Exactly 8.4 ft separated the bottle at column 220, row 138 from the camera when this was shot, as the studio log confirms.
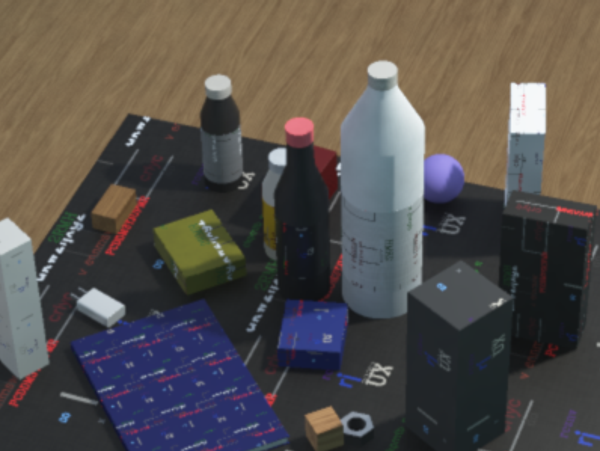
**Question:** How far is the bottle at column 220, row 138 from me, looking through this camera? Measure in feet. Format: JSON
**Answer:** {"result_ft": 8.4}

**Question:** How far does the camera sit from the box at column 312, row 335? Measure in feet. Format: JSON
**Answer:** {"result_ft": 7.8}

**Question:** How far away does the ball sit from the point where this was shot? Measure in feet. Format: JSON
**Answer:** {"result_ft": 8.3}

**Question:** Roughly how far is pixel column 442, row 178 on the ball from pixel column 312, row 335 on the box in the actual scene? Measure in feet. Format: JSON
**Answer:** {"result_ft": 0.9}

